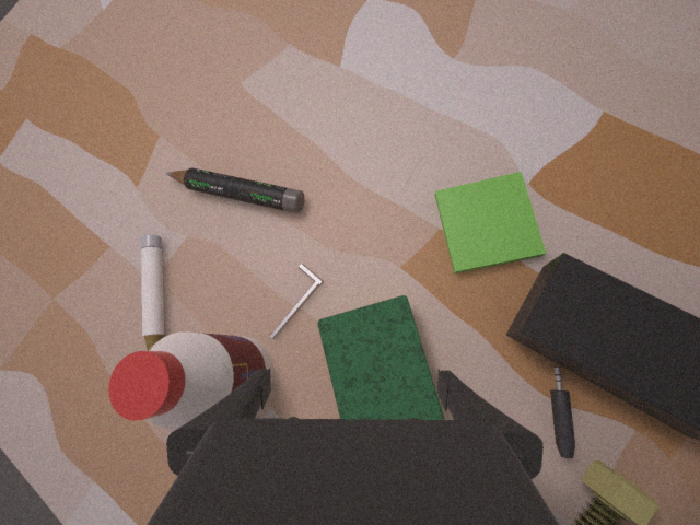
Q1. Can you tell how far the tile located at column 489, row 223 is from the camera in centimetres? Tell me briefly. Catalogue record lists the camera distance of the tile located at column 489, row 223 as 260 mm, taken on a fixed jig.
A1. You said it's 26 centimeters.

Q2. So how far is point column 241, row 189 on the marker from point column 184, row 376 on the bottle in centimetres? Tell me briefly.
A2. 14.7 centimeters

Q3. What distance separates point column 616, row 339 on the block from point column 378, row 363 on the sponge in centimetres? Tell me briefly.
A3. Straight line: 12.5 centimeters.

